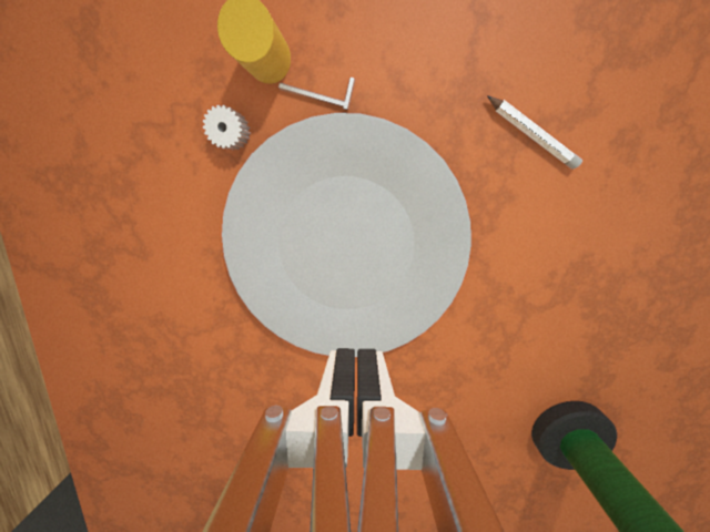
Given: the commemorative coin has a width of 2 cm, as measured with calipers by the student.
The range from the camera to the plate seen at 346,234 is 29.3 cm.
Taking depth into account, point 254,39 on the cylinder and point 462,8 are 17.3 cm apart.
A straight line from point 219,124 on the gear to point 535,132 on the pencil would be 28.1 cm long.
